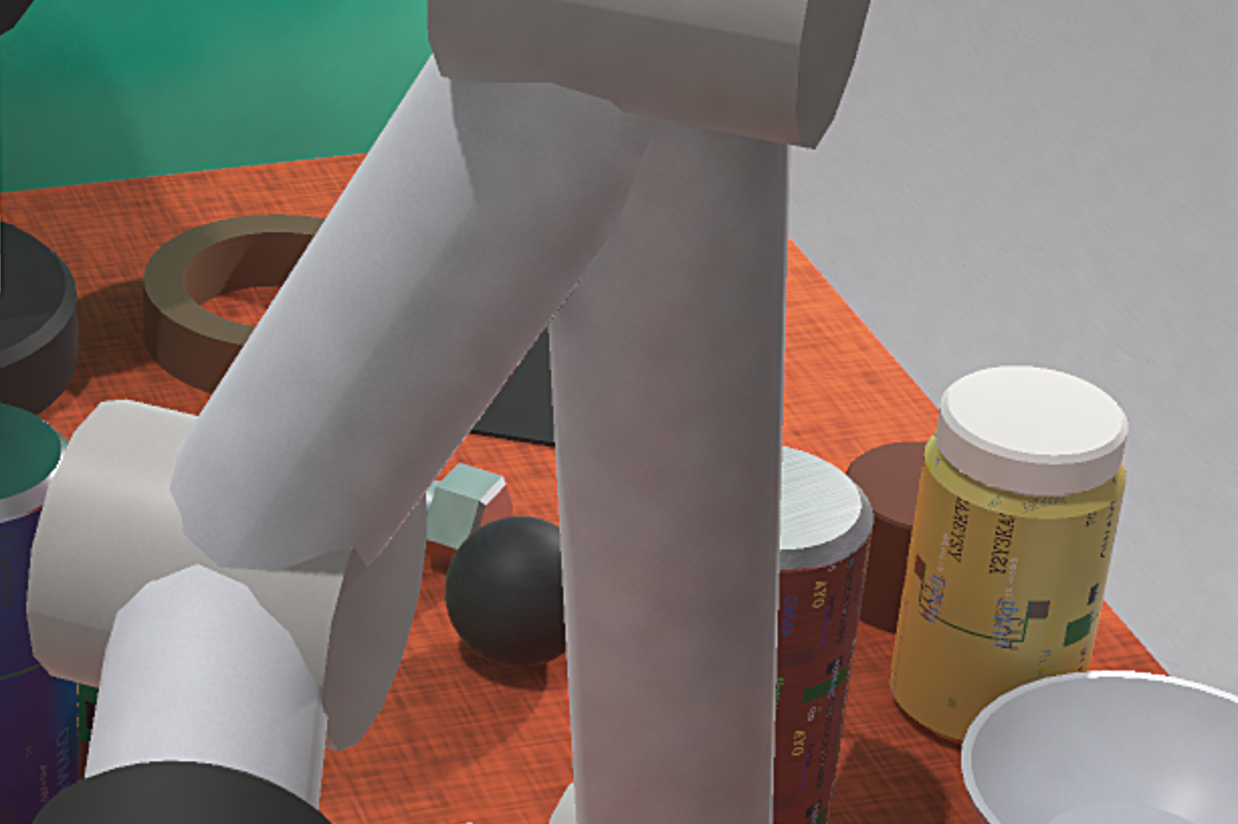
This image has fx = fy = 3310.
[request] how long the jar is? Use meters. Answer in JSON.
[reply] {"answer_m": 0.108}
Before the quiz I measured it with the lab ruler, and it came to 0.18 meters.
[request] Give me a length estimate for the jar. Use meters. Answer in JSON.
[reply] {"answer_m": 0.18}
